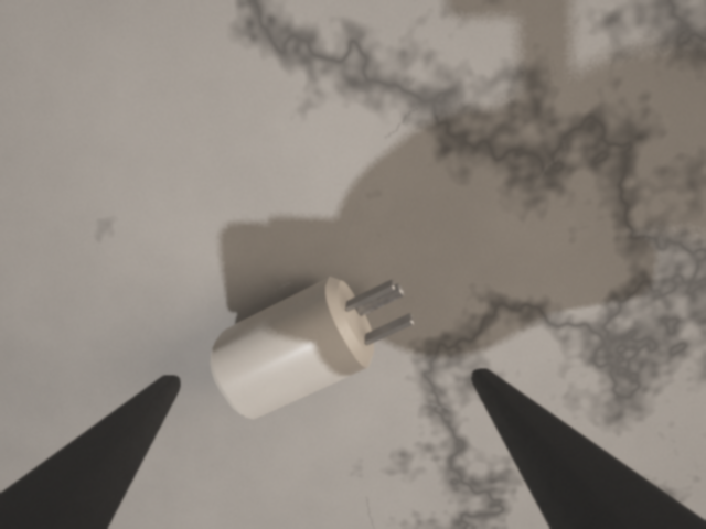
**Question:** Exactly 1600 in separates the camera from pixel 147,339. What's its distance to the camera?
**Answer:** About 7 in, going by the photo. Is 1600 in a typo?

